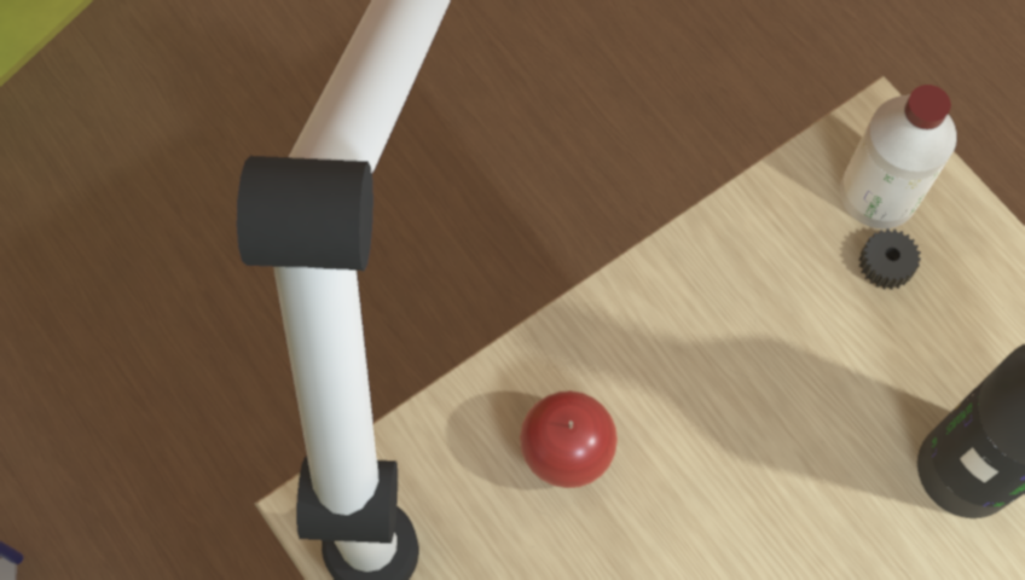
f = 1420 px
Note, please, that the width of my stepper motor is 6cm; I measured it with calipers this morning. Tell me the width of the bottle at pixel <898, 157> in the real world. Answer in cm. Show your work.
Depth ≈ 105.4 cm
Edges: (862, 136), (938, 174)
Apparent size = √((938 − 862)² + (174 − 136)²) = 85 px
Real size = depth × apparent size / focal length = 105.4 × 85 / 1420 = 6.3 cm
